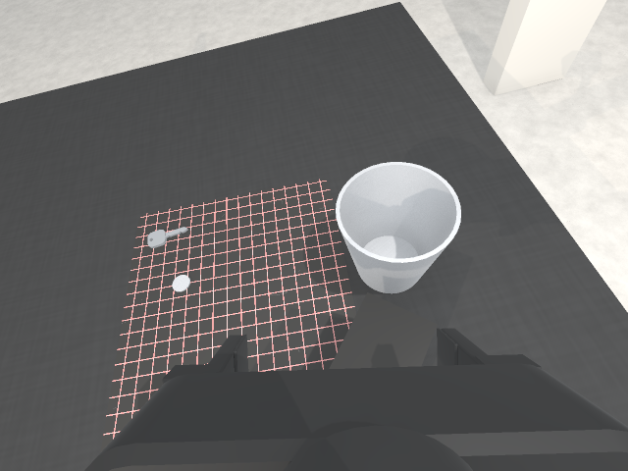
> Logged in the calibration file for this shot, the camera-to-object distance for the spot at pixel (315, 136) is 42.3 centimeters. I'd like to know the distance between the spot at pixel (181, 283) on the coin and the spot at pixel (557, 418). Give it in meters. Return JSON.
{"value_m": 0.324}
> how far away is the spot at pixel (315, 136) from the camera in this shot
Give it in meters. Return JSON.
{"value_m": 0.423}
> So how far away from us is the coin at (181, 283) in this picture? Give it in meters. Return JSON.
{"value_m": 0.338}
